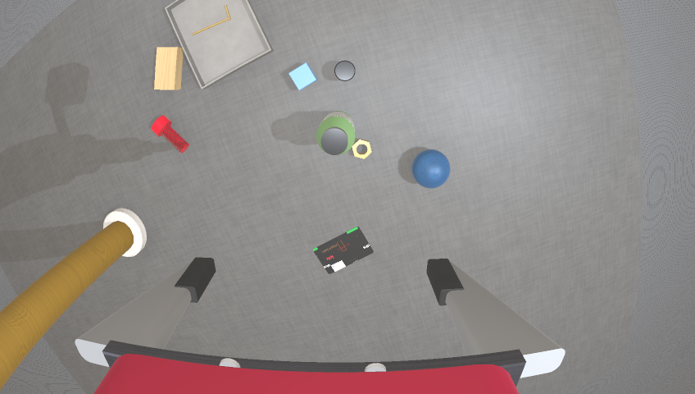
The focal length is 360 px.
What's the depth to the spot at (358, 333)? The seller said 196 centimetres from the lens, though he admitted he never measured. Approximately 64 centimetres.
